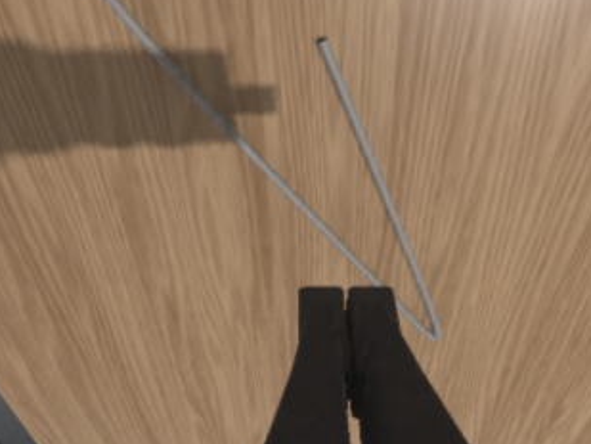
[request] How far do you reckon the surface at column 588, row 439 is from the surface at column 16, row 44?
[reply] 0.435 m or so.
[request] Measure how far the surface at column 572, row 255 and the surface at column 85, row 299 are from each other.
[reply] I get 0.255 m.
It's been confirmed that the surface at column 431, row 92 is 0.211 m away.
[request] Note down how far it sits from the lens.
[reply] The camera is 0.211 m from the surface at column 431, row 92.
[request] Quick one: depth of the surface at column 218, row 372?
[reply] The depth is 0.339 m.
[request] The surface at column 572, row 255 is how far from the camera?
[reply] Depth: 0.272 m.
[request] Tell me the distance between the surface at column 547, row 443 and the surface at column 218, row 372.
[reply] Straight line: 0.273 m.
